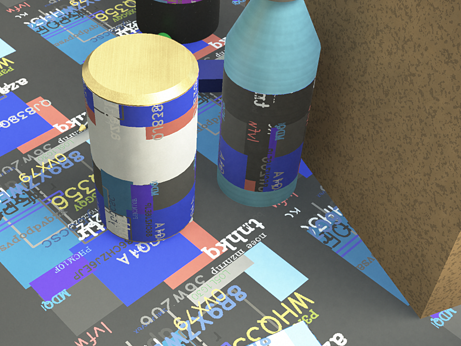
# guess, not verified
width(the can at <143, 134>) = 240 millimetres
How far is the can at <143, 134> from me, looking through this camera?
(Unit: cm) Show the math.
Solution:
True size ≈ 6.3 cm
Endpoints: (89, 138), (196, 138)
Size in pixels = 196 − 89 = 107 px
Focal length ≈ 700 px
Depth = focal length × true size / size in pixels = 700 × 6.3 / 107 = 41.2 cm
